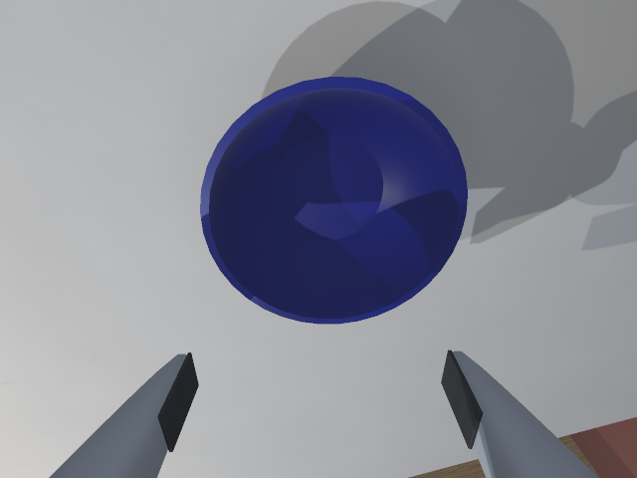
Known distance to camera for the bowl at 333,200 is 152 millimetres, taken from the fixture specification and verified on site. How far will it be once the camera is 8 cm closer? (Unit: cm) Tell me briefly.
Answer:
Going by the figure you gave, it's 7.2 cm.
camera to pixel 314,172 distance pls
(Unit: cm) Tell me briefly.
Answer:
14.5 cm from the camera.
